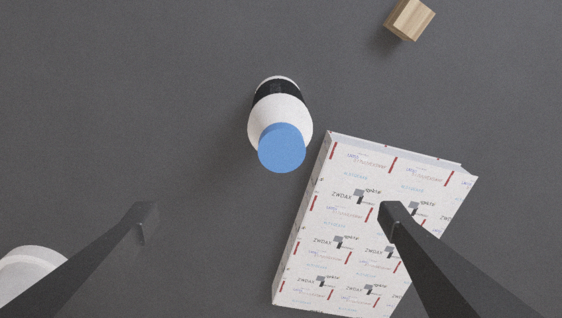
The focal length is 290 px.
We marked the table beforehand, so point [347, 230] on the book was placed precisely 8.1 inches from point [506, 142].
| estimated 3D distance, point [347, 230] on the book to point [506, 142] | 8.1 inches |
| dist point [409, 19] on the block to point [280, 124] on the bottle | 6.4 inches |
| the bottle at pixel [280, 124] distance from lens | 7.1 inches |
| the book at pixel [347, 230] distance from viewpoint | 13.2 inches |
